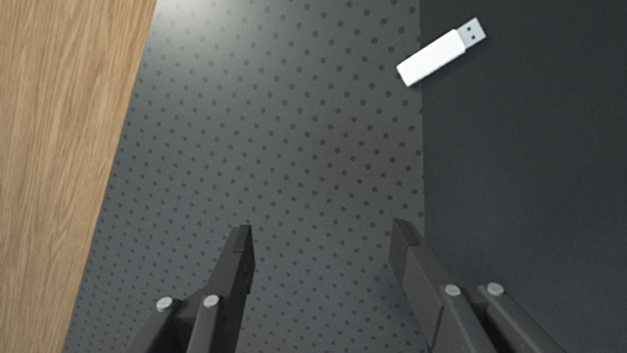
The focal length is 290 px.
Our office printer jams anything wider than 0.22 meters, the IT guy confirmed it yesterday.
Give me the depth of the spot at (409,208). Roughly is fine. It's 0.2 meters away.
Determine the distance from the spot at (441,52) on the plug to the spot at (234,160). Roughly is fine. 0.15 meters or so.
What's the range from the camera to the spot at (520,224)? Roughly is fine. Roughly 0.19 meters.
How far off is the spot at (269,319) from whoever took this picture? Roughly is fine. 0.24 meters from the camera.
